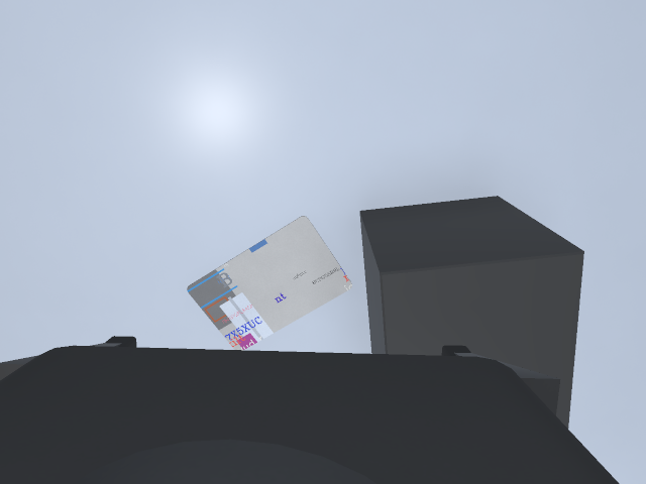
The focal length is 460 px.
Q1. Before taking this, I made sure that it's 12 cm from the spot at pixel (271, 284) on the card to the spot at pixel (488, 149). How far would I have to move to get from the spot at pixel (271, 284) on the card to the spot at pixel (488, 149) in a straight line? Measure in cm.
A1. I'll go with the given 12 cm.

